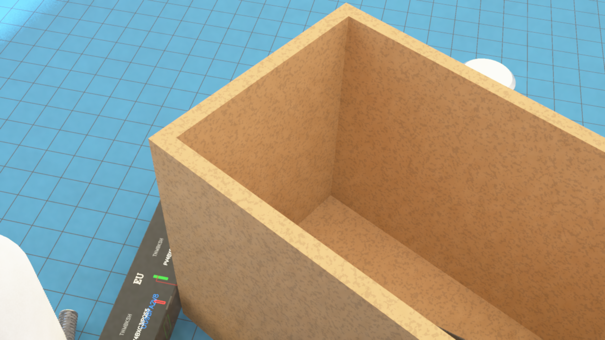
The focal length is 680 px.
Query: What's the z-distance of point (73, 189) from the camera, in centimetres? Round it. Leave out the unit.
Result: 68
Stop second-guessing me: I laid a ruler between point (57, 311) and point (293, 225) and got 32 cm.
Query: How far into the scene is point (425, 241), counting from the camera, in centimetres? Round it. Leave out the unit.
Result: 65
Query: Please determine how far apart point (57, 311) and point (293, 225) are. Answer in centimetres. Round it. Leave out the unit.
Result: 32
